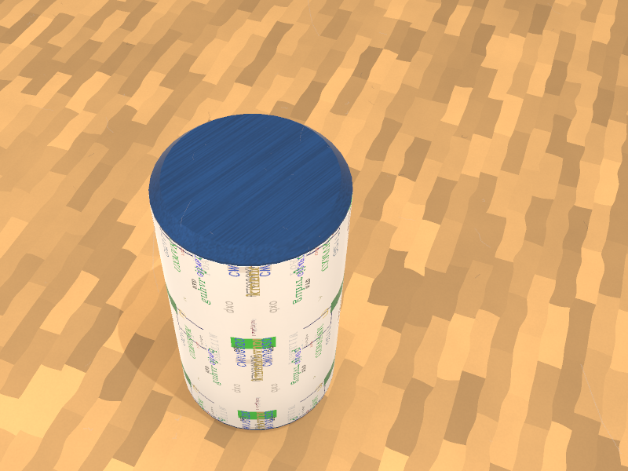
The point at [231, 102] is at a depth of 45 cm.
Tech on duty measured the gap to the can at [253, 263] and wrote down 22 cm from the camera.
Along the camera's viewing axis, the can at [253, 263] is 22 cm out.
